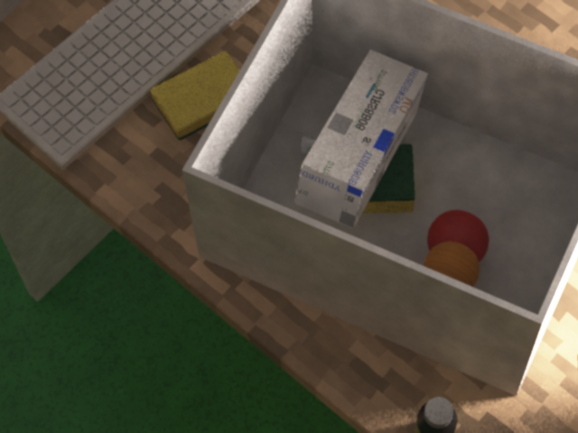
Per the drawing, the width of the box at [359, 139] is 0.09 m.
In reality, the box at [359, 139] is 0.09 m wide.
